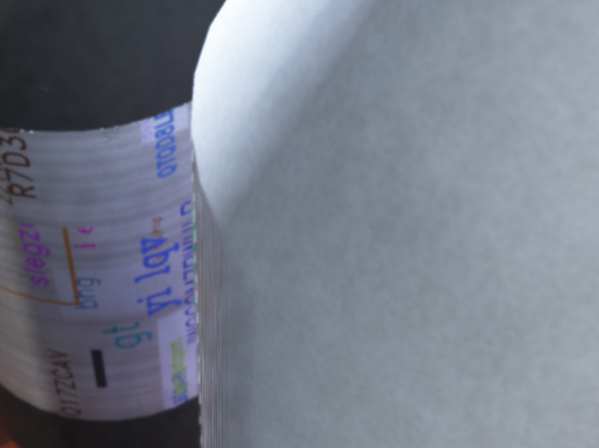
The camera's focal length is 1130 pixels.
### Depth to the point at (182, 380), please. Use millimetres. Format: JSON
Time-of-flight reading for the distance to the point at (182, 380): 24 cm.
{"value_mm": 240}

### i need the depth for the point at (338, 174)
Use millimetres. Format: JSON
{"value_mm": 75}

